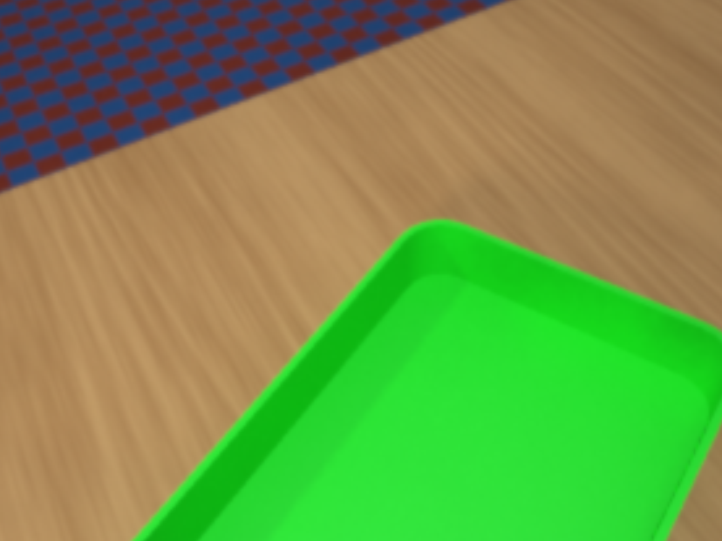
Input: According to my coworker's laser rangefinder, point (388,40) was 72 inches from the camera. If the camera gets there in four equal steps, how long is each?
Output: 18 inches
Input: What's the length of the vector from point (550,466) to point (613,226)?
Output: 5.3 inches
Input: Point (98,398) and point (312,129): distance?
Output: 7.4 inches
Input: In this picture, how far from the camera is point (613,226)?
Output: 14.2 inches
